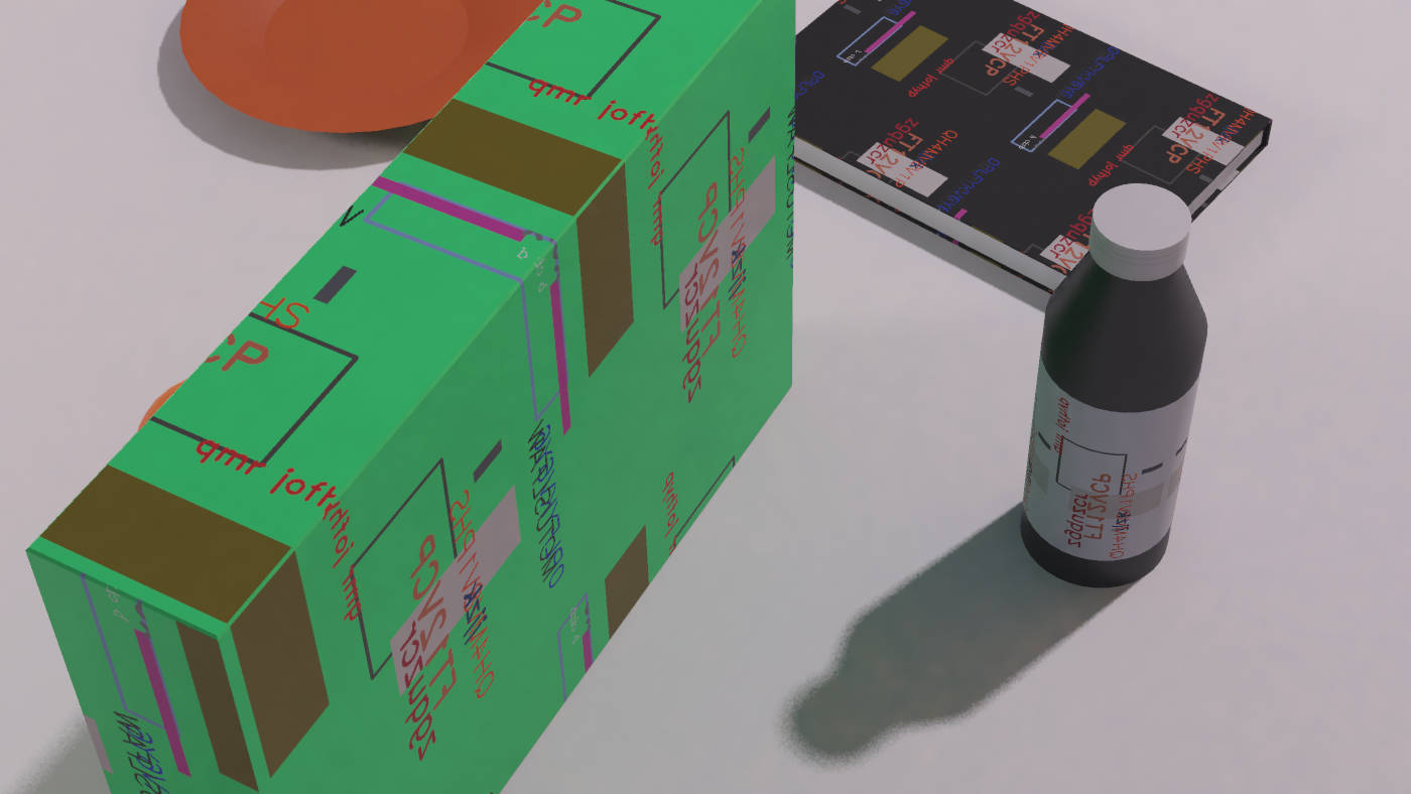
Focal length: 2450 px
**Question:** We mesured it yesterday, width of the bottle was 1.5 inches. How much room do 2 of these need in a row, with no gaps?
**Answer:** 3 inches

